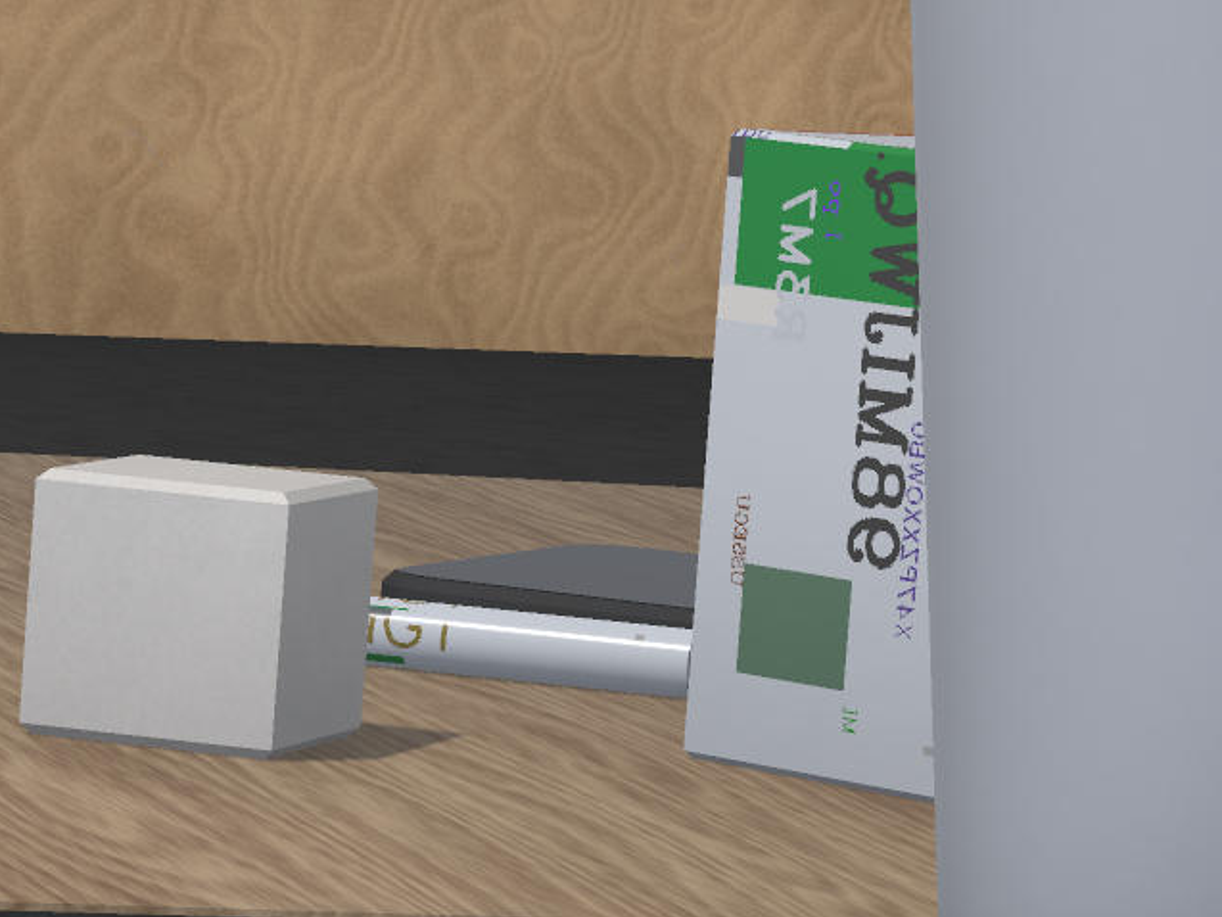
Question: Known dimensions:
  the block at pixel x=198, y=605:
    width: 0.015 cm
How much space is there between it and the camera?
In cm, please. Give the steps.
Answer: 0.015 cm can't be right, so I'll go by the picture.
Physical span ≈ 4.0 cm
Endpoints: (29, 594), (367, 619)
Span in the image = √((367 − 29)² + (619 − 594)²) = 339 px
Focal length ≈ 7800 px
Distance from the camera = focal length × physical span ÷ span in the image = 7800 × 4.0 ÷ 339 = 92.0 cm
